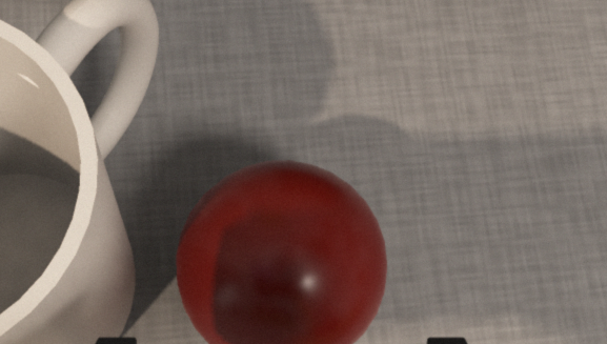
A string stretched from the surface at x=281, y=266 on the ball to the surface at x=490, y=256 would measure 0.09 m.
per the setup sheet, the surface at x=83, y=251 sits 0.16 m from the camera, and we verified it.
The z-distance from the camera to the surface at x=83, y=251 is 0.16 m.
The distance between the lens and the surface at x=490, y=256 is 0.28 m.
